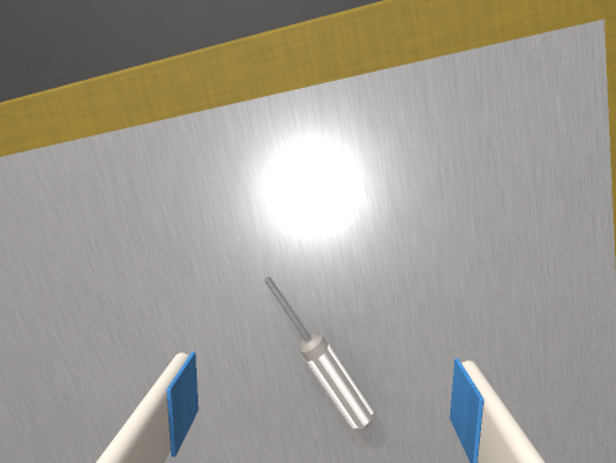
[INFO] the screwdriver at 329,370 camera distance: 0.248m
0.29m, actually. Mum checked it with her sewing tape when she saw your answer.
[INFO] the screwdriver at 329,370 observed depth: 0.29m
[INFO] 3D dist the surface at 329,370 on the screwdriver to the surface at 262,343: 0.054m
